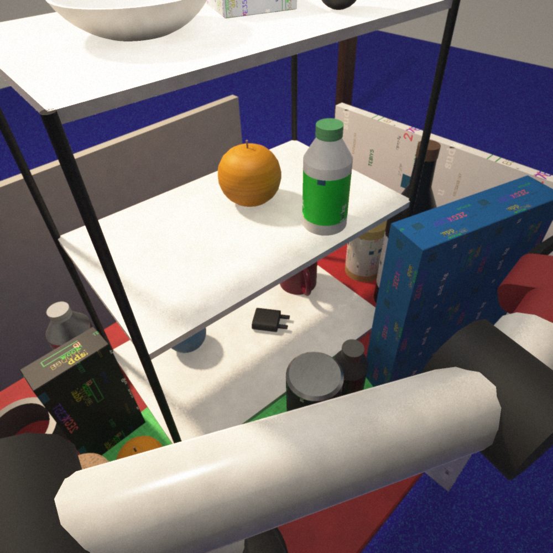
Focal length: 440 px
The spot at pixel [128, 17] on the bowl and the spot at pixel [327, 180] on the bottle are 25.1 cm apart.
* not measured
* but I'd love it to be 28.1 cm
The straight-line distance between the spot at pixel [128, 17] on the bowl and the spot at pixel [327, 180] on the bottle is 25.1 cm.
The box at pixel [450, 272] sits 50.3 cm from the camera.
